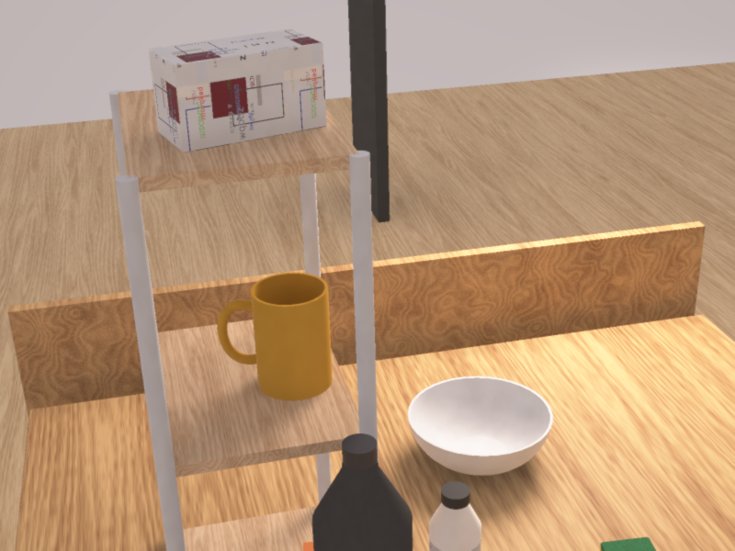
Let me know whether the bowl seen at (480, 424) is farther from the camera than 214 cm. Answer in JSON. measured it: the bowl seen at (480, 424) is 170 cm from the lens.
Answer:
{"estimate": false}
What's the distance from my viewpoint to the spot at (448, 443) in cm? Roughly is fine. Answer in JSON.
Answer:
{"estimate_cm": 167}
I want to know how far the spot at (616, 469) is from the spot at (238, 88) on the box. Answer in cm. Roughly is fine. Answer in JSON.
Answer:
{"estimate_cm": 91}
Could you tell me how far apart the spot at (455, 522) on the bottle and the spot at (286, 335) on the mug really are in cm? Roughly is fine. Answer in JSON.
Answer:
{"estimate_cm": 33}
